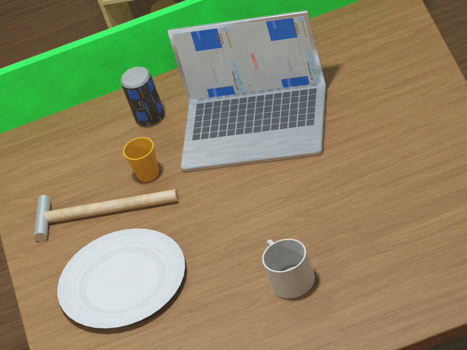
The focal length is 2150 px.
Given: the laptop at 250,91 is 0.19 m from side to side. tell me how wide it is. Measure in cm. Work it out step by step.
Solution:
Physical size = 19.0 cm (as stated)
There's nothing to calculate: the width is 19.0 cm.
